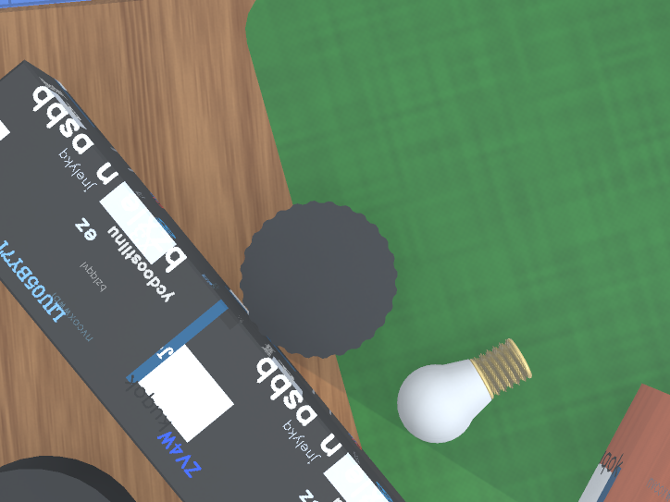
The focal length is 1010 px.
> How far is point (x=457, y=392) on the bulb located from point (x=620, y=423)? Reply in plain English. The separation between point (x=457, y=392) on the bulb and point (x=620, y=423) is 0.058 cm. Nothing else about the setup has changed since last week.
About 0.058 meters, going by the photo. Is 0.058 cm a typo?
